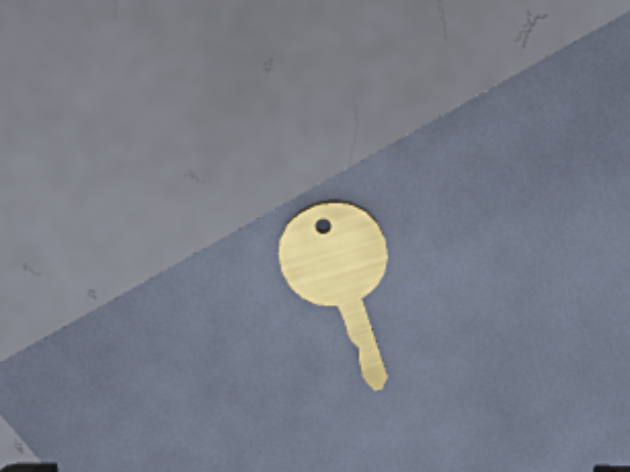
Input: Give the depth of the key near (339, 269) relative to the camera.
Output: 184 mm
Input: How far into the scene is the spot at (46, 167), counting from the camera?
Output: 181 mm
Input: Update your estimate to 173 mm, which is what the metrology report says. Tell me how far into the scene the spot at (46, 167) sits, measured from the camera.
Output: 173 mm
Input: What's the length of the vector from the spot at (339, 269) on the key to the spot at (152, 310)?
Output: 47 mm
